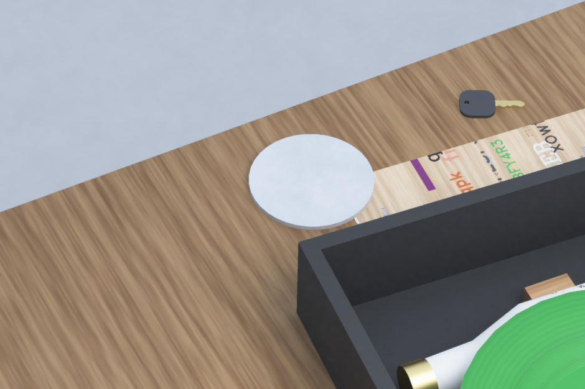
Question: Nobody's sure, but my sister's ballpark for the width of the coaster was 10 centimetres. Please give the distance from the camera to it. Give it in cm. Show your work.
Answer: True size ≈ 9.1 cm
Edge pixels: (249, 182), (373, 182)
Size in the image = 373 − 249 = 124 px
Focal length ≈ 2090 px
Depth = focal length × true size ÷ size in the image = 2090 × 9.1 ÷ 124 = 153.4 cm
